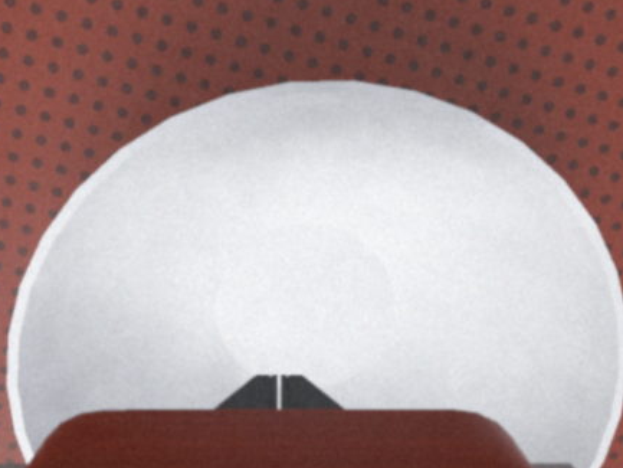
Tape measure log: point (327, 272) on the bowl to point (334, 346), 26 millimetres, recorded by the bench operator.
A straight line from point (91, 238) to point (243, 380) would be 77 millimetres long.
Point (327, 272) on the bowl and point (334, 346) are 26 millimetres apart.
